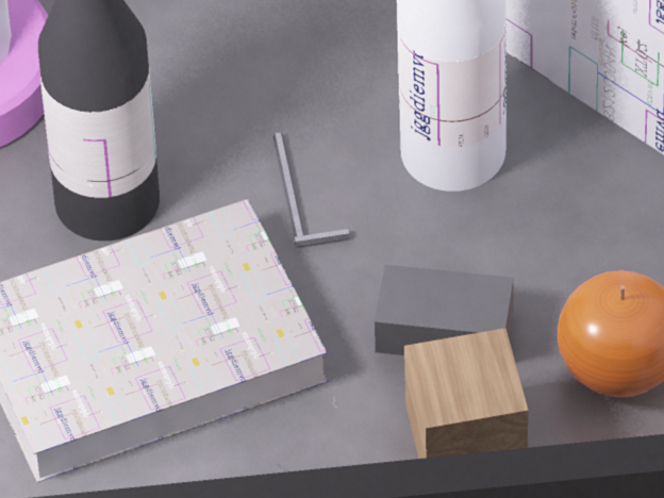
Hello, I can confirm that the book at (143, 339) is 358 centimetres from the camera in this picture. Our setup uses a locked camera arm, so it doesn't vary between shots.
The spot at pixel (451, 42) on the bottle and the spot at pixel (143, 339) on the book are 29 centimetres apart.
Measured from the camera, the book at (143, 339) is 358 centimetres away.
